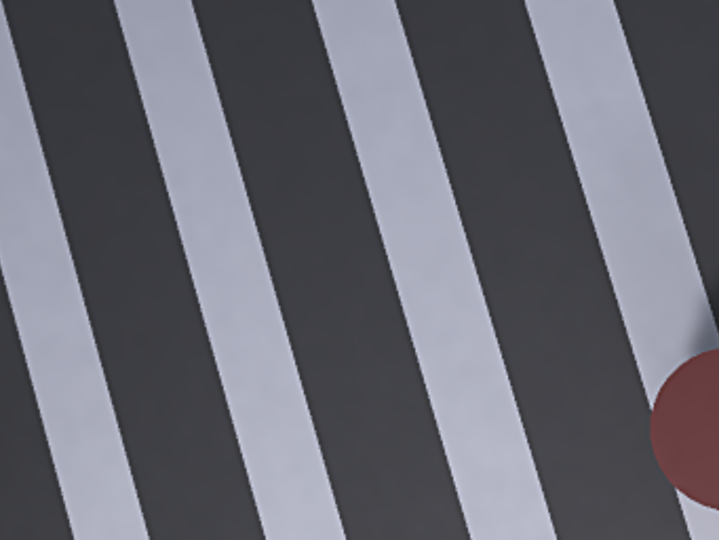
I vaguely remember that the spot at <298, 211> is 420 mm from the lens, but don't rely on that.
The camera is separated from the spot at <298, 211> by 425 mm.
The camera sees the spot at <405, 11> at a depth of 417 mm.
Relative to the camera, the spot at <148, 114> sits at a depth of 439 mm.
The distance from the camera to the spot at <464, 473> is 408 mm.
